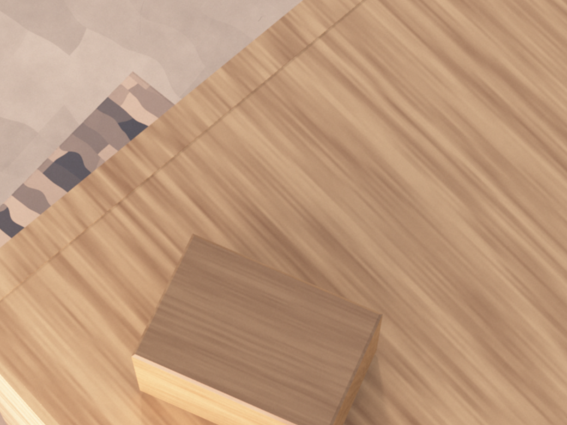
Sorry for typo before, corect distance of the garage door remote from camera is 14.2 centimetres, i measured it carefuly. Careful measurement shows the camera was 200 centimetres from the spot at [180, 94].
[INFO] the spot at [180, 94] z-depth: 200 centimetres
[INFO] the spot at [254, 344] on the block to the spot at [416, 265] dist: 8 centimetres
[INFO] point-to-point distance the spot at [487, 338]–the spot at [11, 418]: 20.2 centimetres
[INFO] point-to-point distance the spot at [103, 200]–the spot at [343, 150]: 8.7 centimetres
